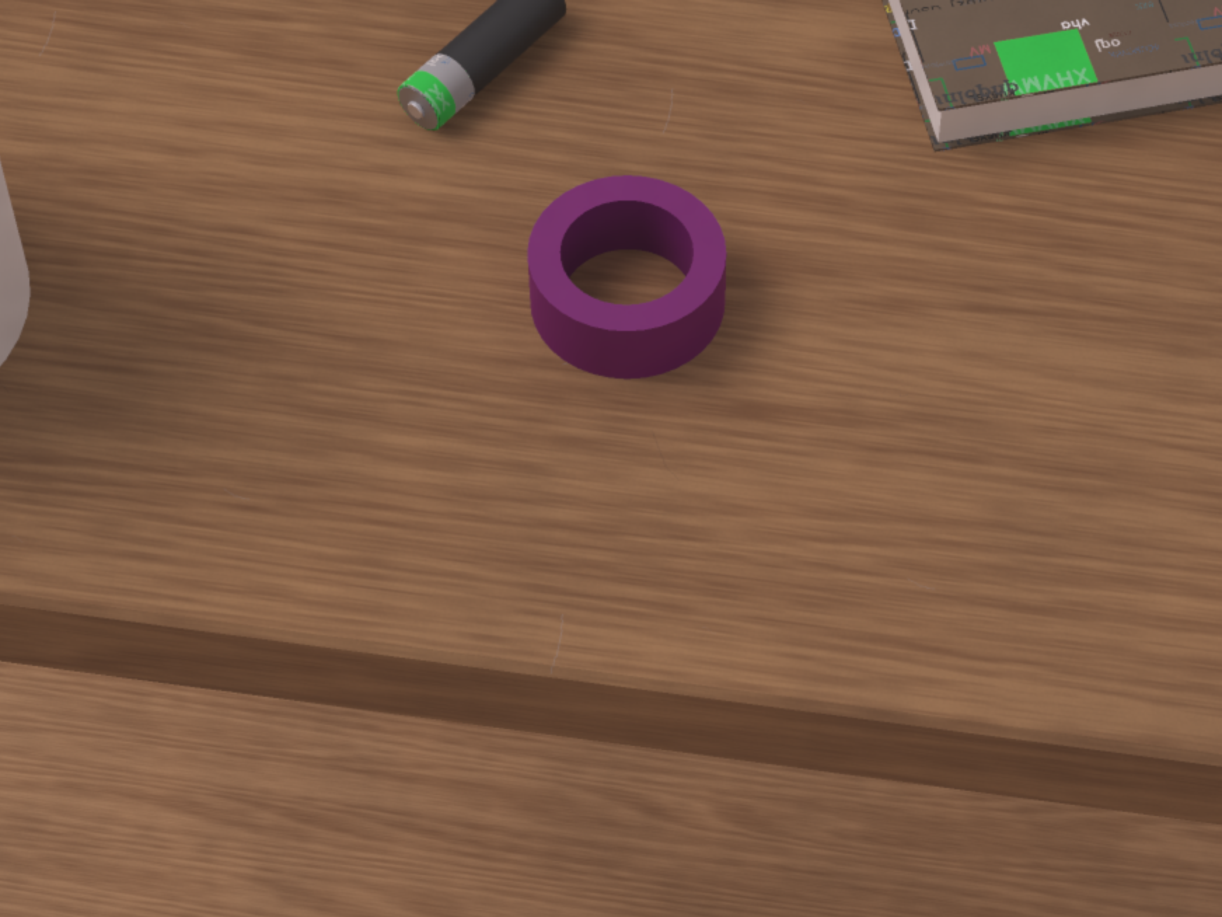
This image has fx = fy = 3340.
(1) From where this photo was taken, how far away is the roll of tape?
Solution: Its depth is about 81.8 cm.
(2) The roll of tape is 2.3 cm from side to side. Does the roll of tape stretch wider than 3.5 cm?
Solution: no
